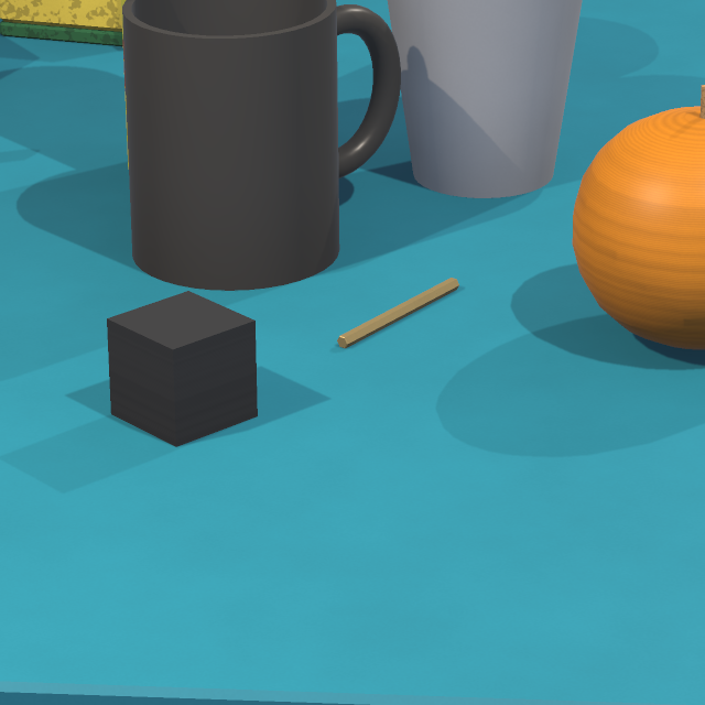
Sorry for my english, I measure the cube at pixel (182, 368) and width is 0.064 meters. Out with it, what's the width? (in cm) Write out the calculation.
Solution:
Real span = 6.4 cm (from the question)
So the width is 6.4 cm.
